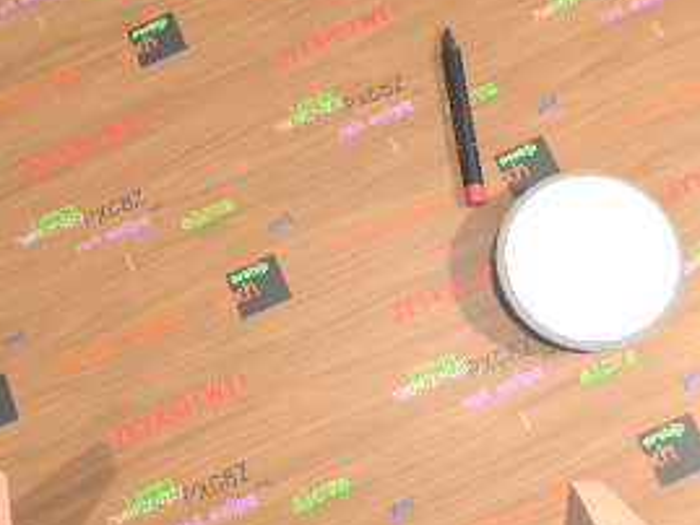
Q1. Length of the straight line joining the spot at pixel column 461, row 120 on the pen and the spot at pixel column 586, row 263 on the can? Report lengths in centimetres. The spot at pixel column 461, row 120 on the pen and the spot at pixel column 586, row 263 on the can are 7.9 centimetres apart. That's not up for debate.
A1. 7.9 centimetres.

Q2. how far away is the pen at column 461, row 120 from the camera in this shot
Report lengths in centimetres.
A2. 31.7 centimetres.

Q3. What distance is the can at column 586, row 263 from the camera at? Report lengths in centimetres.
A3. 28.5 centimetres.

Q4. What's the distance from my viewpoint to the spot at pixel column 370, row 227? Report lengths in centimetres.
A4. 32.1 centimetres.

